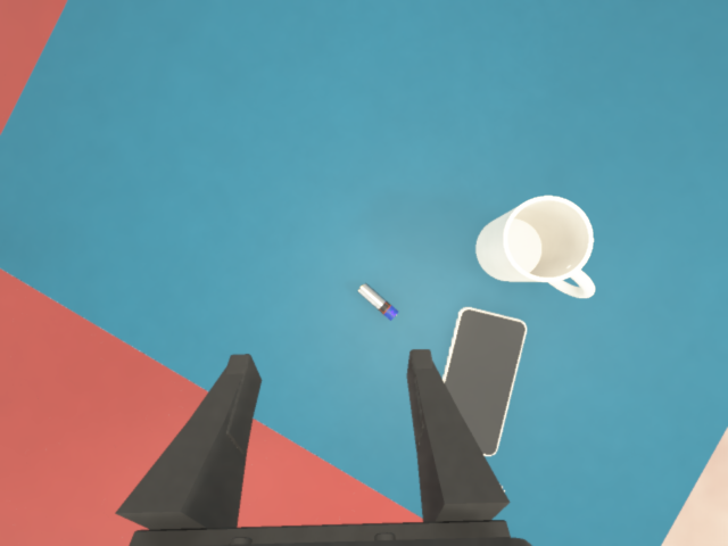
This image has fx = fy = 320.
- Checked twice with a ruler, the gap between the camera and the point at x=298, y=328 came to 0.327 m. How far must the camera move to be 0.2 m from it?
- 0.127 m
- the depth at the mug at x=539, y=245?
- 0.306 m
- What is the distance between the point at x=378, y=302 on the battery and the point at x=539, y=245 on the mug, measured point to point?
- 0.164 m
